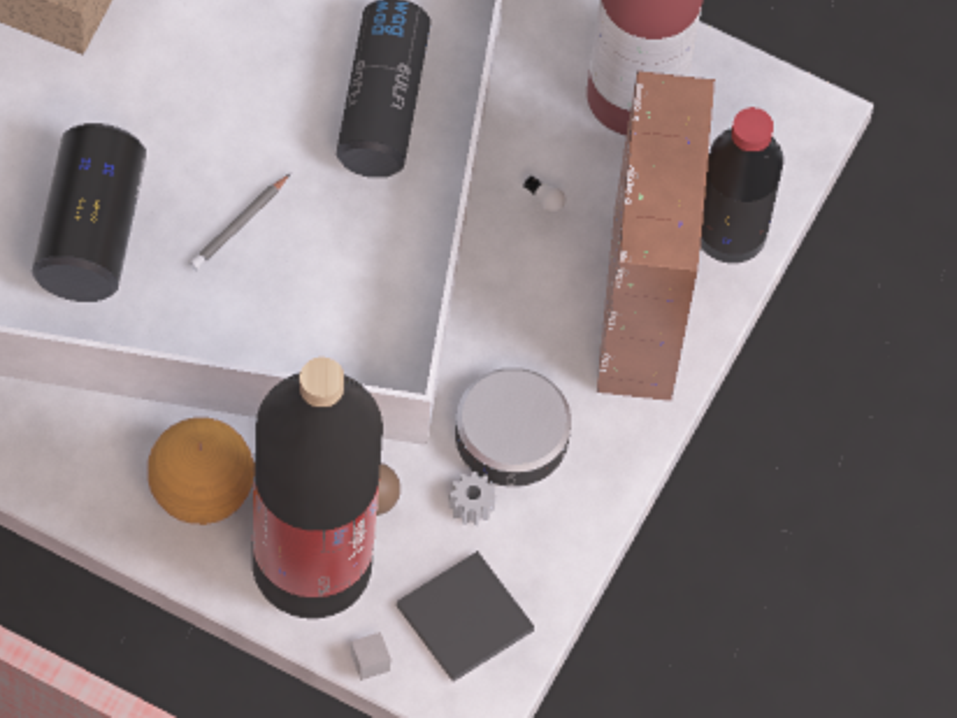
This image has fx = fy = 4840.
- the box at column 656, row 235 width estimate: 0.2 ft.
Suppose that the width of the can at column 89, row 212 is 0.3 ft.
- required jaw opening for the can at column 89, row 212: 0.3 ft.
